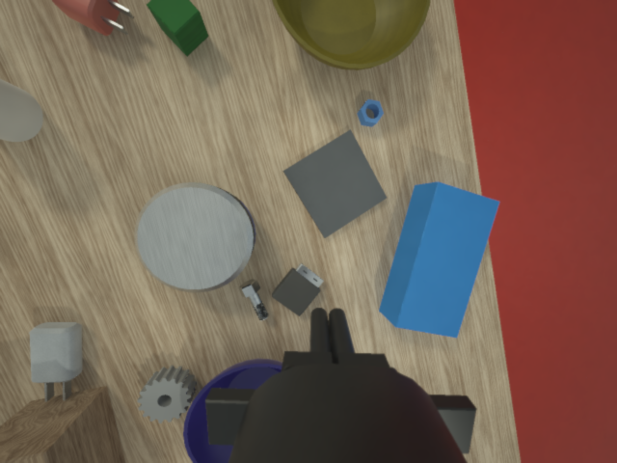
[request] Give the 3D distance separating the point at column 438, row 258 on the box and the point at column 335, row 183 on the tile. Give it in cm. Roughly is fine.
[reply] Just about 12 cm.
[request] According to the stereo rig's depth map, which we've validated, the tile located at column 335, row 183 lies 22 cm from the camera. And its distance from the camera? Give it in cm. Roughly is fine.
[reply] That's 22 cm.
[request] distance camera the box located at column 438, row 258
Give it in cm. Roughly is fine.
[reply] That's 21 cm.
